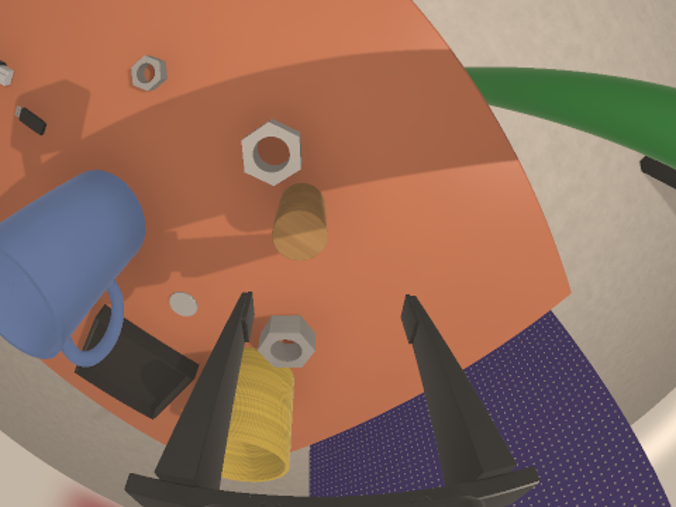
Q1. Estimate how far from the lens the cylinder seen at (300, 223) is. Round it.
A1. 0.17 metres

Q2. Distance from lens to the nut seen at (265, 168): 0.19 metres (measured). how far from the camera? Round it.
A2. 0.19 metres

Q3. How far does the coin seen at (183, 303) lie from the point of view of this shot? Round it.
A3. 0.25 metres

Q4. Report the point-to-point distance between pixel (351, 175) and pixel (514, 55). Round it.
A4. 1.01 metres

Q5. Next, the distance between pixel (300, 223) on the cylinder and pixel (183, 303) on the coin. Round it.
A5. 0.14 metres

